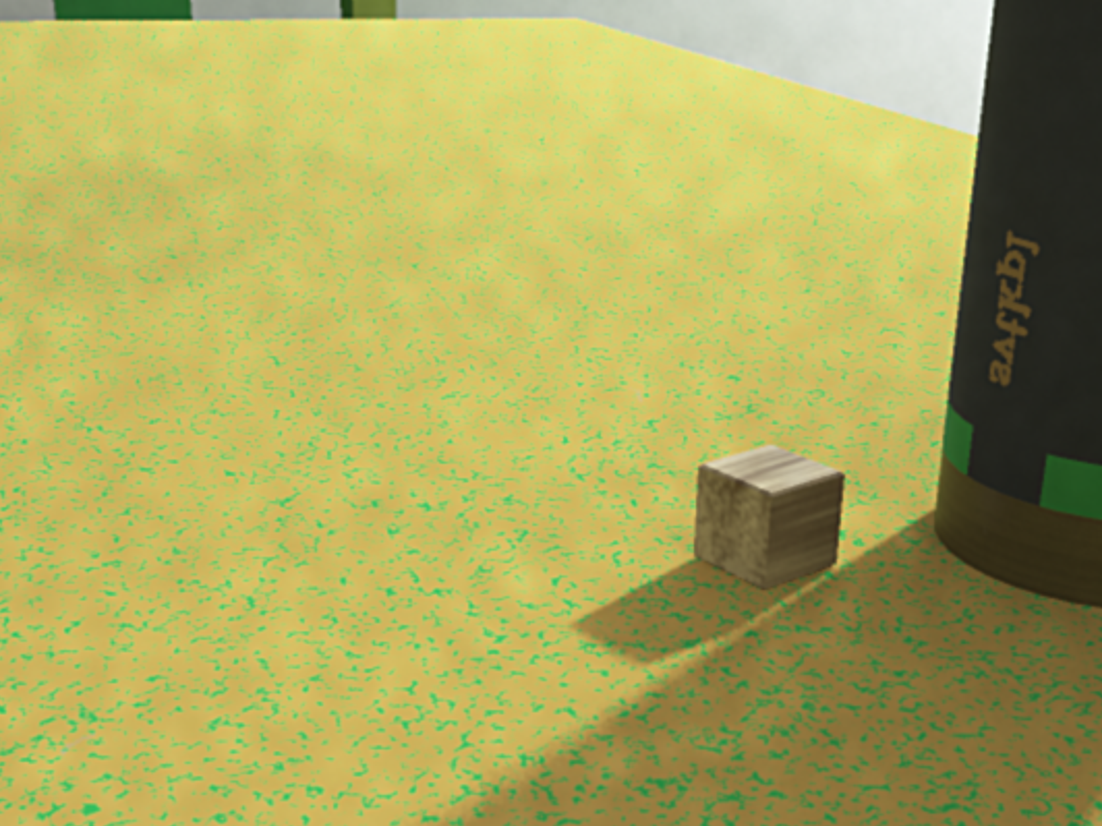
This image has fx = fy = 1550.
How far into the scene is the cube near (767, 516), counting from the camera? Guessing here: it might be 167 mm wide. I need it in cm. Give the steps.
Real span: about 2.3 cm
Endpoints: (696, 511), (839, 523)
Span in pixels = sqrt((839 - 696)^2 + (523 - 511)^2) = 144 px
Depth = focal length * real span / span in pixels = 1550 * 2.3 / 144 = 24.8 cm
